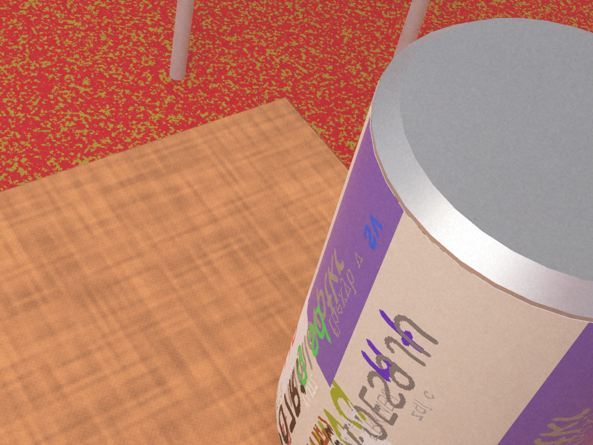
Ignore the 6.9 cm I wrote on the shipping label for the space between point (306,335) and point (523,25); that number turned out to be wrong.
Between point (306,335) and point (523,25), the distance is 8.1 cm.
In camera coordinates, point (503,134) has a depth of 16.2 cm.
